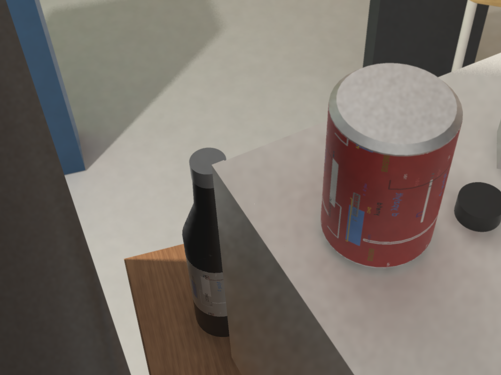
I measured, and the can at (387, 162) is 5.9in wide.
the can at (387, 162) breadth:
5.9in
